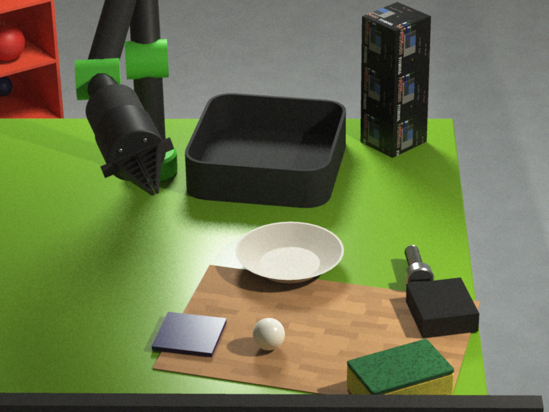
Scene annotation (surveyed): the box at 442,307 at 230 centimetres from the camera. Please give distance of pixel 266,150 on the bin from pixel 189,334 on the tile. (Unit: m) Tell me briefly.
Straight line: 0.5 m.
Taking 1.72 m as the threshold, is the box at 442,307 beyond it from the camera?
yes
